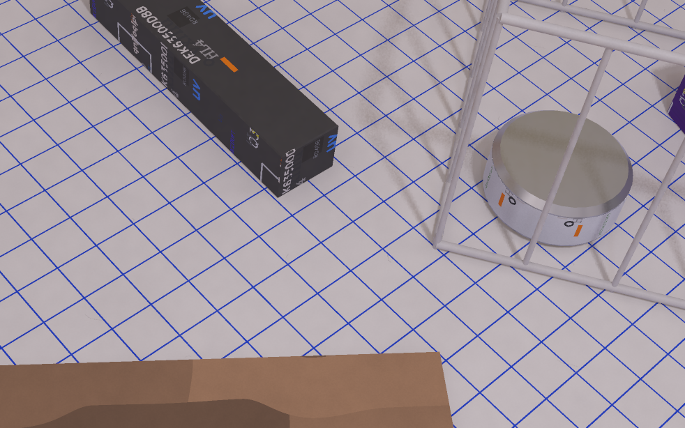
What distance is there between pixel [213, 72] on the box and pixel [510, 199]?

about 0.192 metres

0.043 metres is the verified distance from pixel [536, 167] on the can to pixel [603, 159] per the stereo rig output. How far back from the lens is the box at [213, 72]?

about 0.681 metres

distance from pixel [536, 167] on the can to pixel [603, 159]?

0.043 metres

